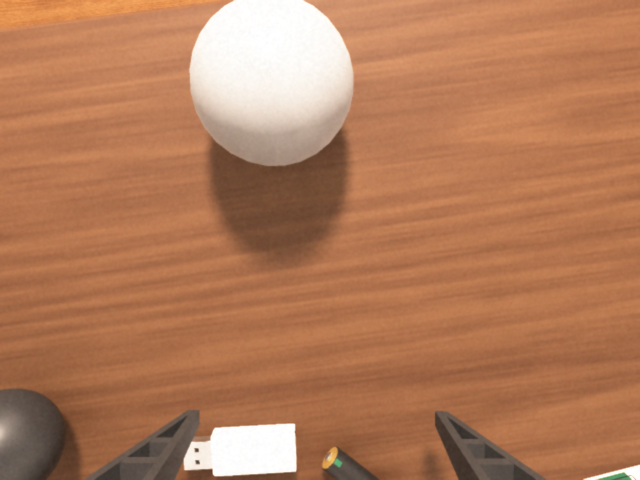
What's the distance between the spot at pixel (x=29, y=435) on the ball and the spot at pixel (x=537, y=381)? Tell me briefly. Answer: roughly 19.5 cm
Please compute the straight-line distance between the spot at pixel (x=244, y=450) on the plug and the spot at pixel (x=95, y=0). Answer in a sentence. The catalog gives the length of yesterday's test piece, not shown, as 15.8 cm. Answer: I'd say 105.6 cm.
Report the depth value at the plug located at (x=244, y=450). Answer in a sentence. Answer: It's roughly 17.9 cm from the lens.
